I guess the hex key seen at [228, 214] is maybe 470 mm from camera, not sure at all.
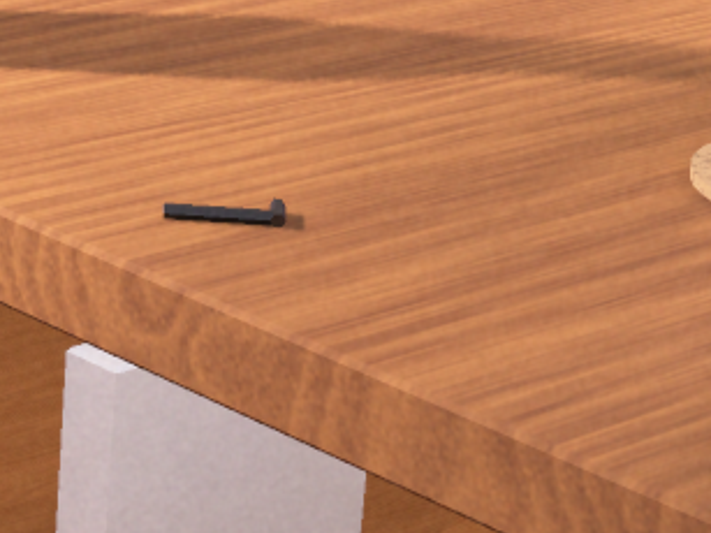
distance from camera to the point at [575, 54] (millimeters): 1173
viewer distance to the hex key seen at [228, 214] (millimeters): 965
